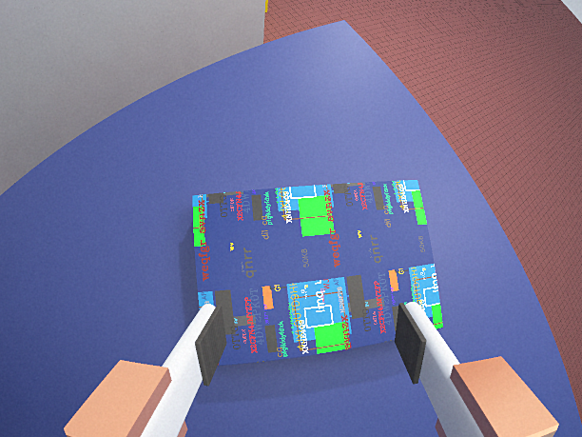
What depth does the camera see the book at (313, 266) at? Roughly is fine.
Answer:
26 cm
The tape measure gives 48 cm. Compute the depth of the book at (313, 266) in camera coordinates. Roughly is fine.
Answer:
48 cm
